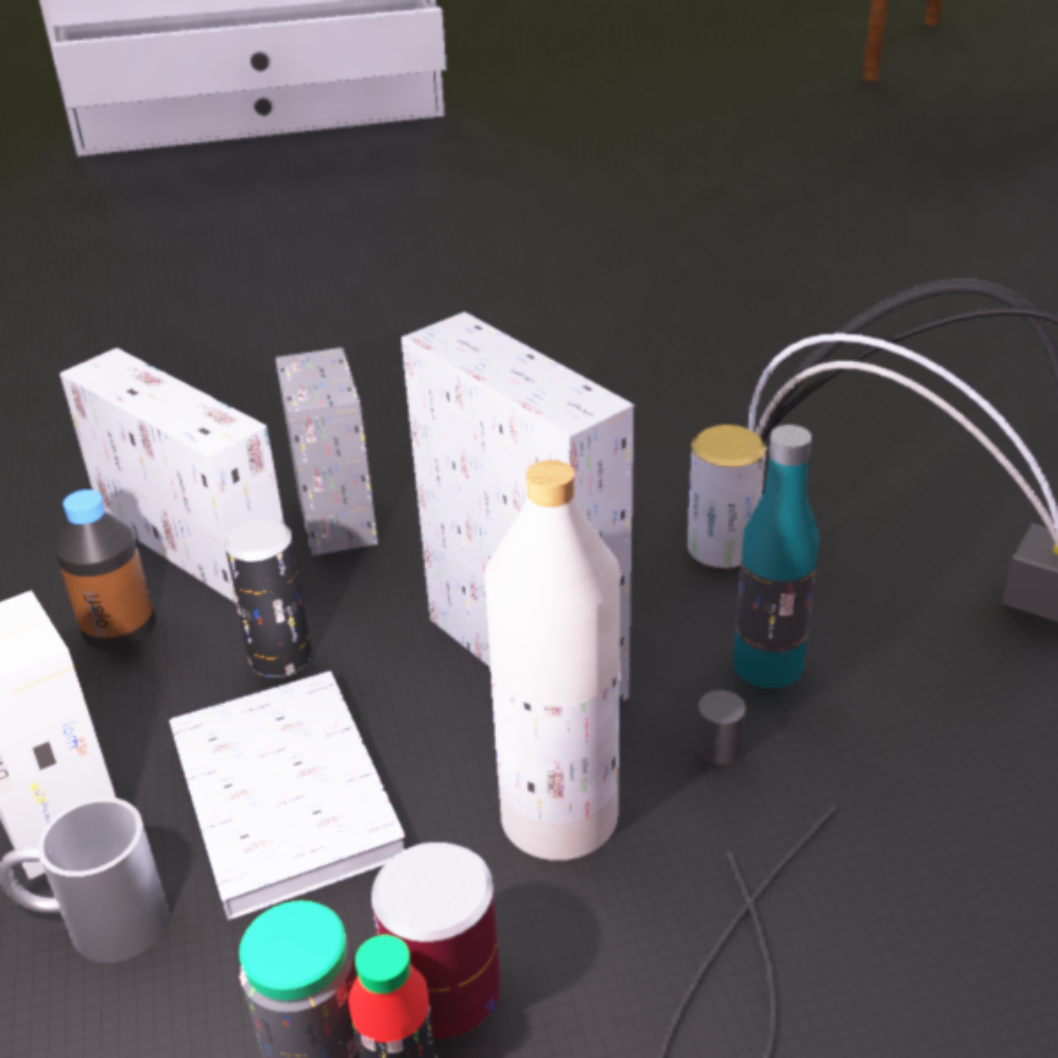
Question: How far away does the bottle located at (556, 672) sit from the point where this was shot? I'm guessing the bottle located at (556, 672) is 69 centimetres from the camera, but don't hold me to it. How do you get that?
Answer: Actual span ≈ 8.4 cm
Edge pixels: (491, 660), (618, 660)
Span in pixels = 618 - 491 = 127 px
Focal length ≈ 1320 px
Depth = focal length × actual span / span in pixels = 1320 × 8.4 / 127 = 87.3 cm
